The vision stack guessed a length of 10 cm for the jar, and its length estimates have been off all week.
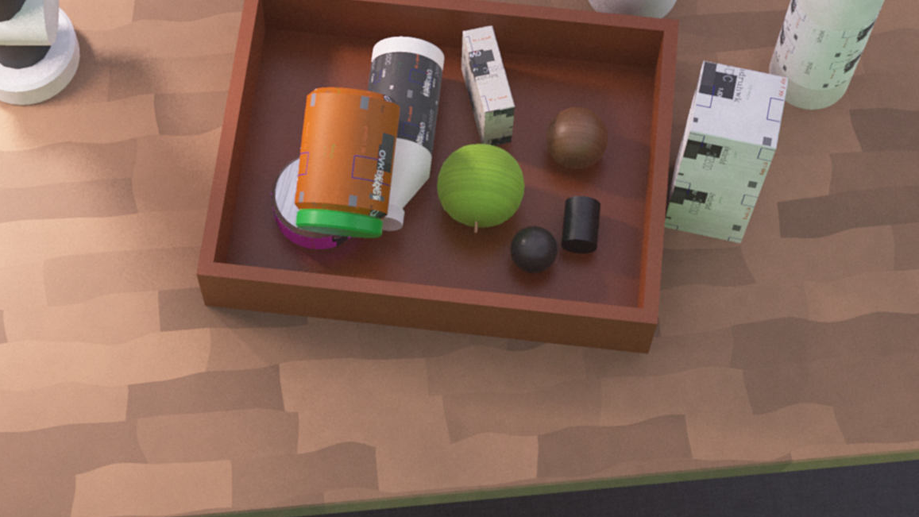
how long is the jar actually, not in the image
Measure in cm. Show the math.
Distance from the camera ≈ 169.9 cm
Endpoints: (337, 234), (355, 89)
Size in pixels = √((355 - 337)² + (234 - 89)²) = 146 px
Focal length ≈ 1980 px
Real size = distance from the camera · size in pixels / focal length = 169.9 · 146 / 1980 = 12.5 cm
